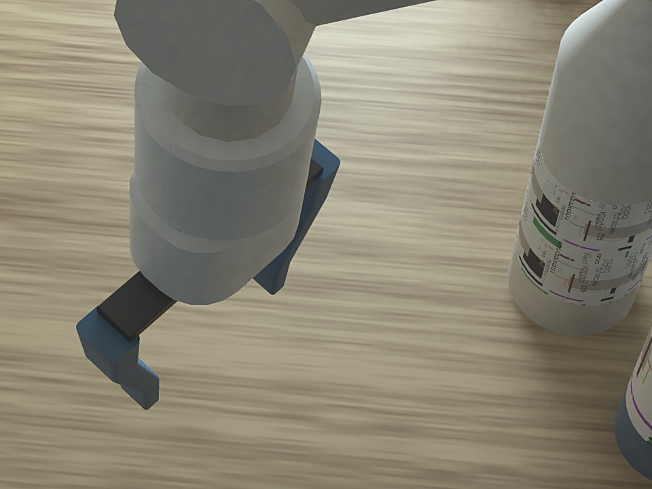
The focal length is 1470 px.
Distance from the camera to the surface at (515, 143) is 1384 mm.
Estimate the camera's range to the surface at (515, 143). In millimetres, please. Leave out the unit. 1384
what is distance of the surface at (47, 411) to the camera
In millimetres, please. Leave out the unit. 1224
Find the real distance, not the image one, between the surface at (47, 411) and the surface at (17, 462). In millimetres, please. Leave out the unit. 50
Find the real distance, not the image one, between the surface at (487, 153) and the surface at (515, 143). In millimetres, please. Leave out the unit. 30
